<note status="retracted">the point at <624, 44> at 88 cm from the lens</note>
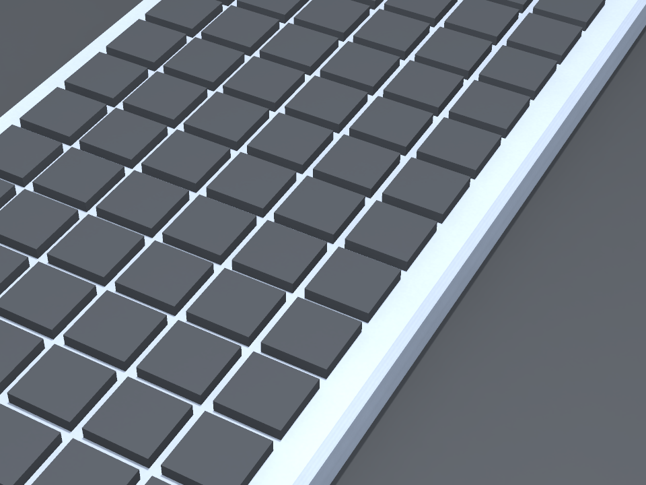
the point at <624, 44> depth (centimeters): 39
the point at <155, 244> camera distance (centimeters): 31
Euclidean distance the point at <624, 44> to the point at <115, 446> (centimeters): 20.3
